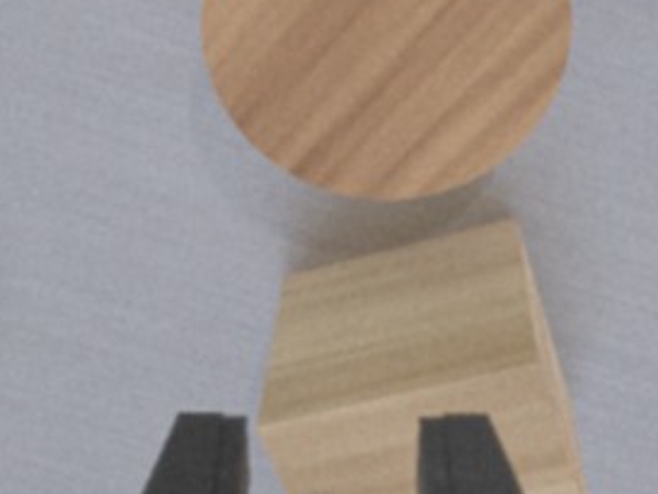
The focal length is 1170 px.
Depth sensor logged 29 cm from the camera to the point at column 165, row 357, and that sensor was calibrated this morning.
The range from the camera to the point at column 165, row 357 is 29 cm.
